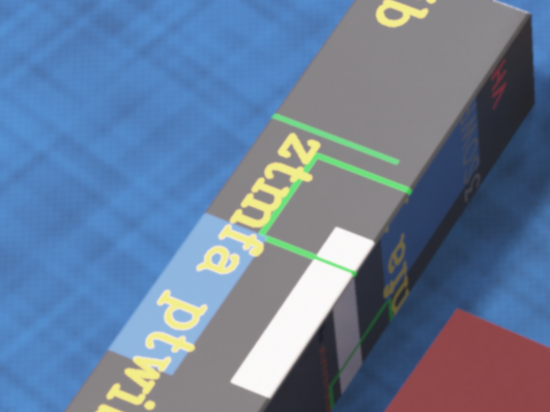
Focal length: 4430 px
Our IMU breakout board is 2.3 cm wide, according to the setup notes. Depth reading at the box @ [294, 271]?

112.7 cm.

